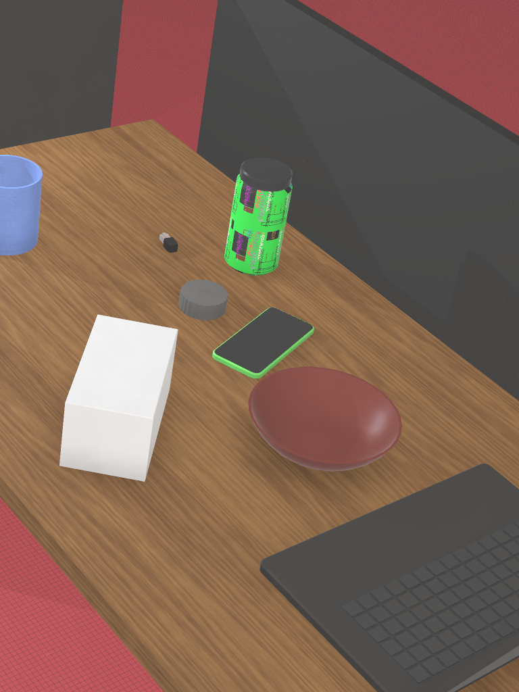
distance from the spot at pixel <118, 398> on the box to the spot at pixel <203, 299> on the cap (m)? approximately 0.32 meters
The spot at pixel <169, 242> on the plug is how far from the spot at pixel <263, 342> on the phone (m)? approximately 0.23 meters
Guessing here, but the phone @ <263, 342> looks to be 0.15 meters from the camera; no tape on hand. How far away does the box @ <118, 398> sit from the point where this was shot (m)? approximately 1.46 meters
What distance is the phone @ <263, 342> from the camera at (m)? approximately 1.72 meters
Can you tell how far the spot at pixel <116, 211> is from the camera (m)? approximately 1.94 meters
